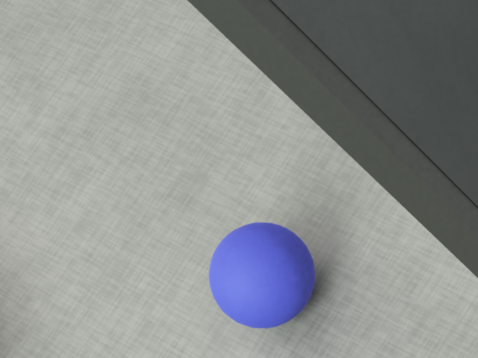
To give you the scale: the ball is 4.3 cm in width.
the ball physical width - 4.3 cm
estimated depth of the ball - 95 cm
